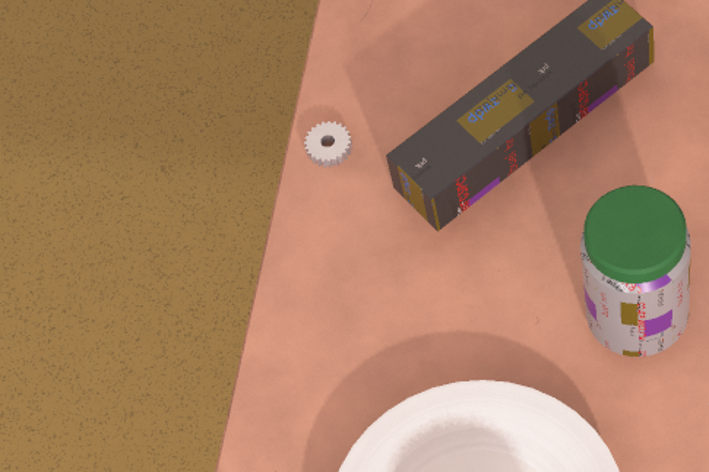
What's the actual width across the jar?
Roughly 61 millimeters

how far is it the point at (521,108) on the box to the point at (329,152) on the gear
Roughly 131 millimeters

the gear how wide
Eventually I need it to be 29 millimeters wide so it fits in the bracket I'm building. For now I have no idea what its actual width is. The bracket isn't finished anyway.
Roughly 31 millimeters

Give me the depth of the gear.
Roughly 1293 millimeters

